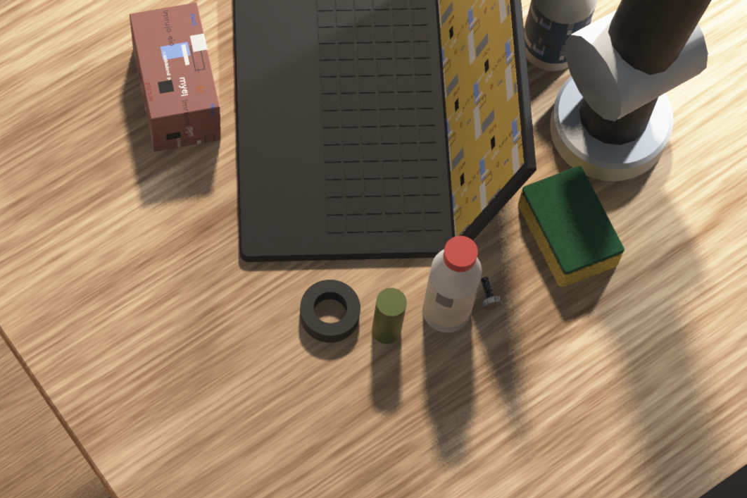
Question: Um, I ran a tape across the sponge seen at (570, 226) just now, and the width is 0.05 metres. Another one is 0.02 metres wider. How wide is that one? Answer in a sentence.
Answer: That would be 0.07 metres.

